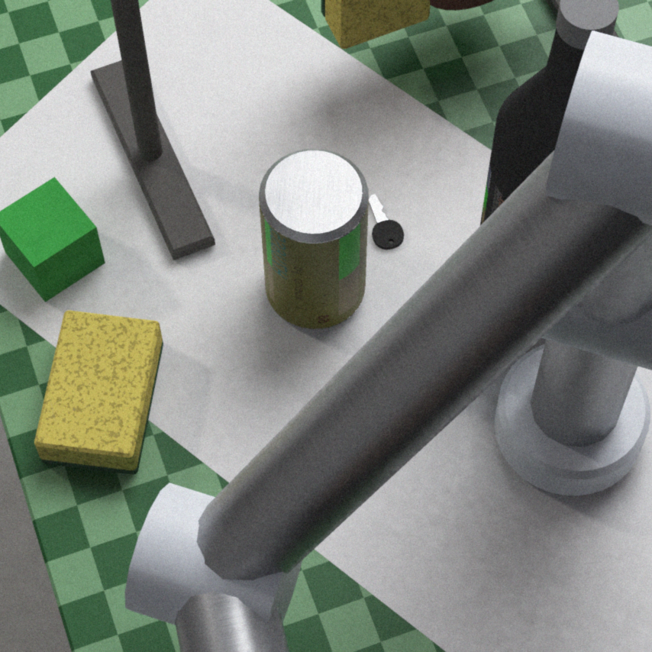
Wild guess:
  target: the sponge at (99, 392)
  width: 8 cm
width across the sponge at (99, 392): 6 cm
